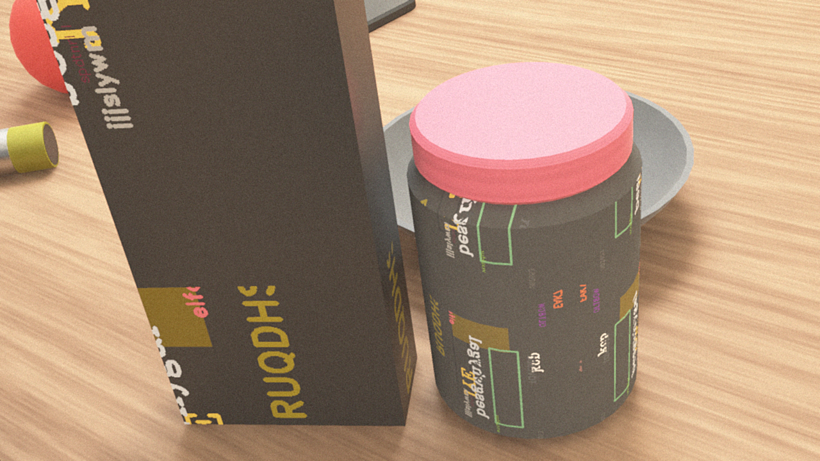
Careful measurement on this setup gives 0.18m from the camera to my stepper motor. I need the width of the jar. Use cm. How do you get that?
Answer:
Depth ~ 29.9 cm
Edge pixels: (417, 250), (639, 250)
Apparent span = 639 - 417 = 222 px
Focal length ~ 940 px
Real span = depth * apparent span / focal length = 29.9 * 222 / 940 = 7.1 cm
